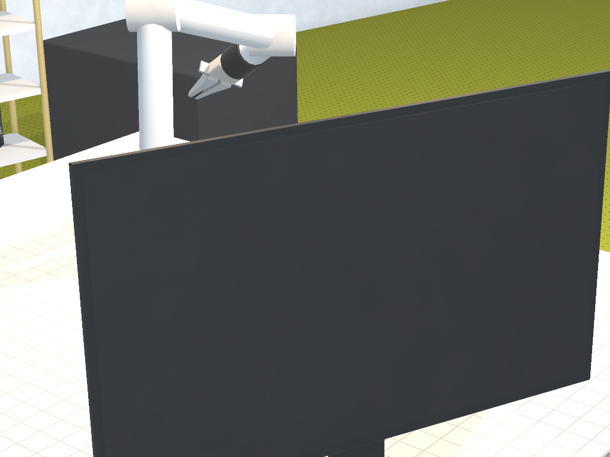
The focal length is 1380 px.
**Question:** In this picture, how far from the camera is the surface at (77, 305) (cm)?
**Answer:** Roughly 202 centimetres.

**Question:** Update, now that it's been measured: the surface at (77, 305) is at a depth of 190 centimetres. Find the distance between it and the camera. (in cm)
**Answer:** 190 centimetres.

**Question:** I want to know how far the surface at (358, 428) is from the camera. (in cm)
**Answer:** Roughly 134 centimetres.

